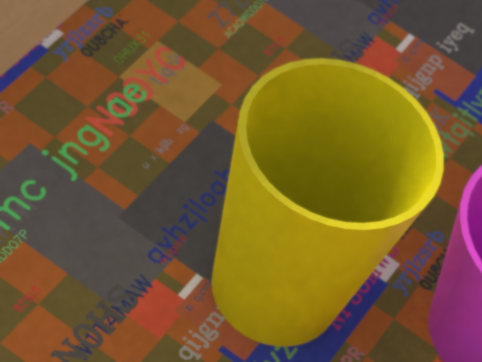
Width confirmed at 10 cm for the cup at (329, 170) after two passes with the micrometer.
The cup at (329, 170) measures 10 cm across.
